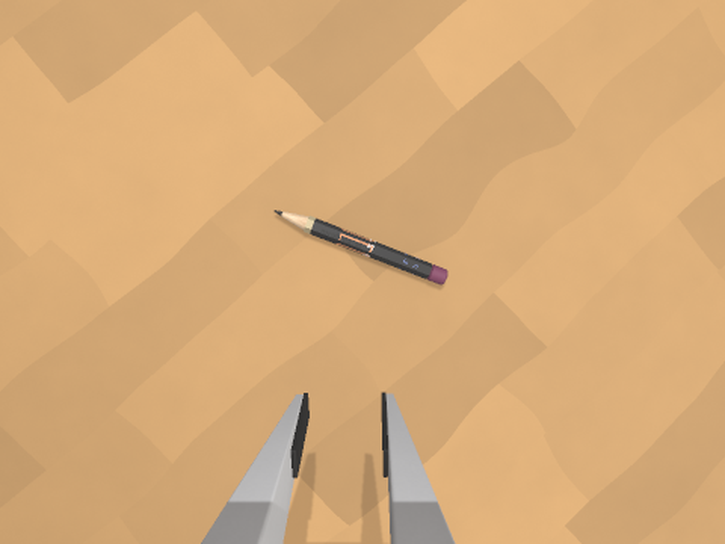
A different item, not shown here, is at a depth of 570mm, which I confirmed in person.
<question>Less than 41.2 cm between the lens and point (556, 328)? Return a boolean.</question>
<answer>True</answer>
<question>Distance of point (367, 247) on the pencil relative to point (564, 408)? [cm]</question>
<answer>Roughly 14.6 cm.</answer>
